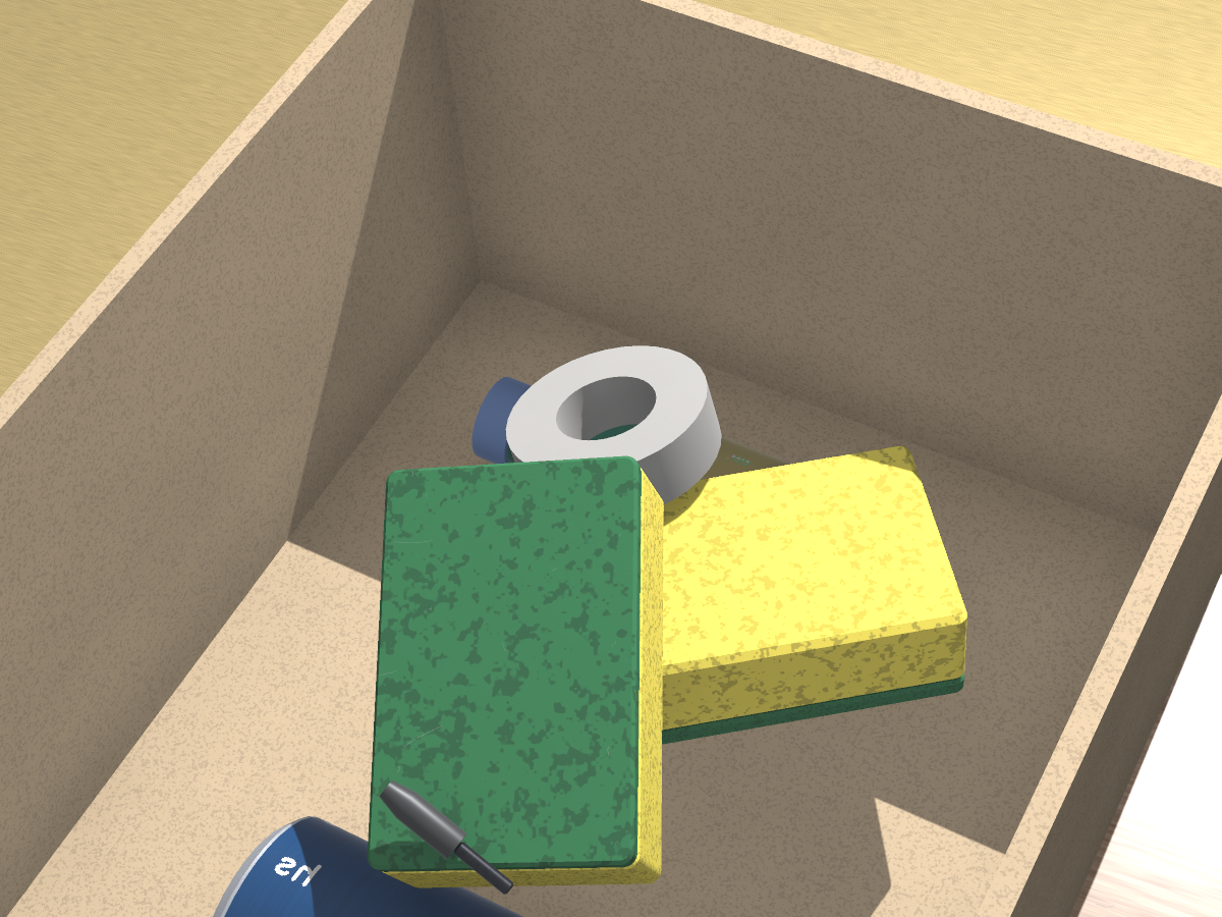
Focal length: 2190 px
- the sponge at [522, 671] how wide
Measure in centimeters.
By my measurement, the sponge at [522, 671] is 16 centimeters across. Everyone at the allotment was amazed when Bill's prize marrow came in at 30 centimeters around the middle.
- 16 centimeters
